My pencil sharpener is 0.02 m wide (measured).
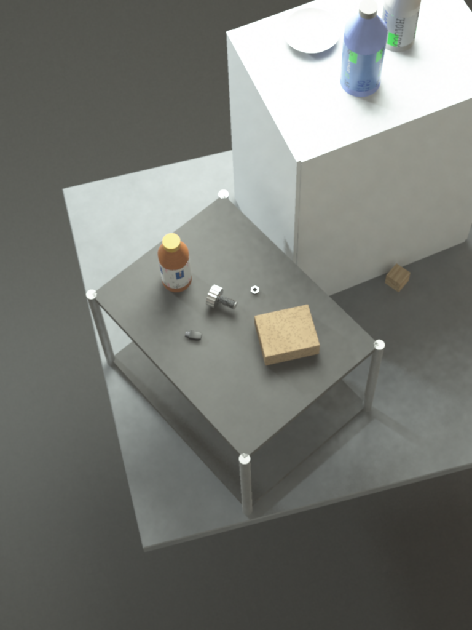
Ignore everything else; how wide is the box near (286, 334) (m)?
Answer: It measures about 0.1 m.
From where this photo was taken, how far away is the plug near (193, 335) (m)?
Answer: I'd estimate 2.05 m.
